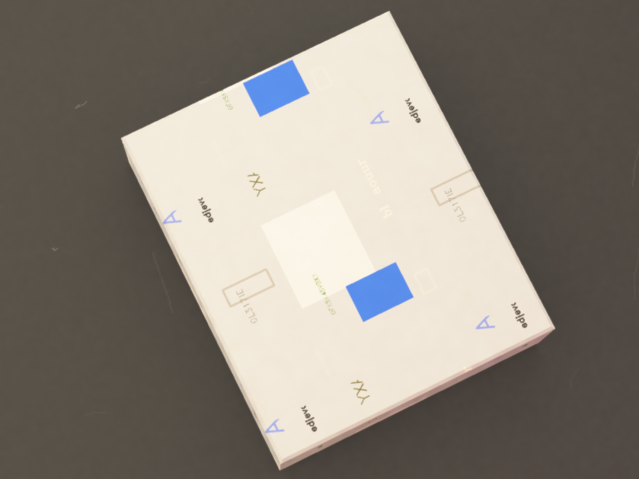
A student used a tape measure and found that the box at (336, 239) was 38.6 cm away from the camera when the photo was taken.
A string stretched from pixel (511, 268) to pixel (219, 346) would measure 6.7 cm.
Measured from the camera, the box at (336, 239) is 38.6 cm away.
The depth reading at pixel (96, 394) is 40.3 cm.
